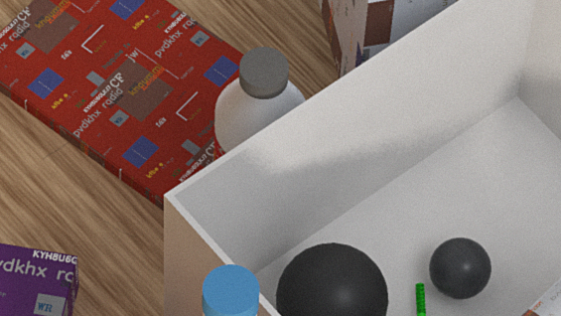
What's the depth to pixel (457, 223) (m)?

1.85 metres.

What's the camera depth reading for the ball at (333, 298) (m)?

1.74 metres.

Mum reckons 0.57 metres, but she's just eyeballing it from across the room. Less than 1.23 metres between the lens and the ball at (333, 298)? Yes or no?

No.

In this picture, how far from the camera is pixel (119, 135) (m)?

1.86 metres.

